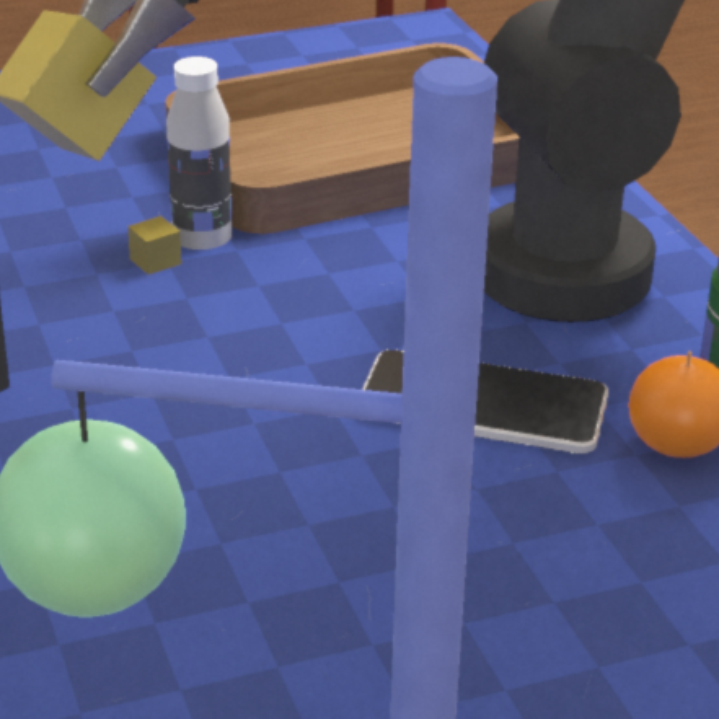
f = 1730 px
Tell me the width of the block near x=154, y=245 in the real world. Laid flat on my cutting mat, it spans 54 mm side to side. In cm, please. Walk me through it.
Real size = 5.4 cm (your figure)
Answer: 5.4 cm
